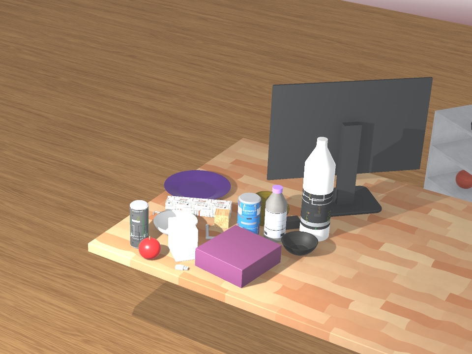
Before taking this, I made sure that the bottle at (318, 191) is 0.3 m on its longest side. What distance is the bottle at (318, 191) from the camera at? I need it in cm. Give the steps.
True span = 30.0 cm (your figure)
Opposite edges: (313, 235), (322, 136)
Span in pixels = sqrt((322 - 313)**2 + (235 - 136)**2) = 99 px
Focal length ~ 940 px
Depth = focal length * true span / span in pixels = 940 * 30.0 / 99 = 284.8 cm
